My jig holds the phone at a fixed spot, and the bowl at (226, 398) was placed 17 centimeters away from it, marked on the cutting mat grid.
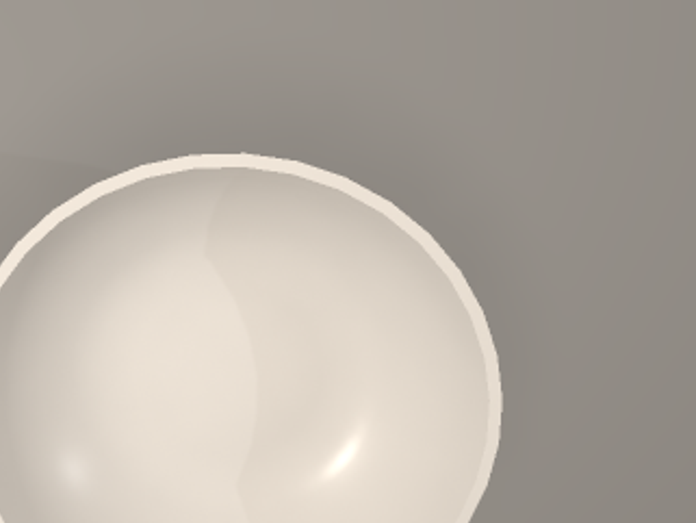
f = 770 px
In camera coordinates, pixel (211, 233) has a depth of 16 centimeters.
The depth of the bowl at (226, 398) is 17 centimeters.
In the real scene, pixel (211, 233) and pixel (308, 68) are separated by 4 centimeters, point to point.
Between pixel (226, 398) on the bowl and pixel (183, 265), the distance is 3 centimeters.
